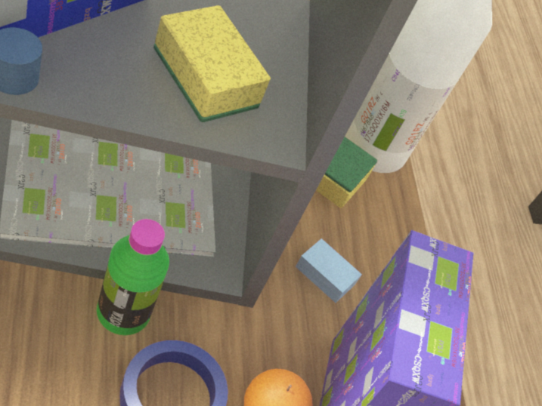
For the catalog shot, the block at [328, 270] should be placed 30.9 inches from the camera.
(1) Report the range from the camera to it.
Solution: 38.3 inches
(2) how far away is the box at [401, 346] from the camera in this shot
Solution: 27.9 inches
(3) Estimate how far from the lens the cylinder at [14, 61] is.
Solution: 27.4 inches
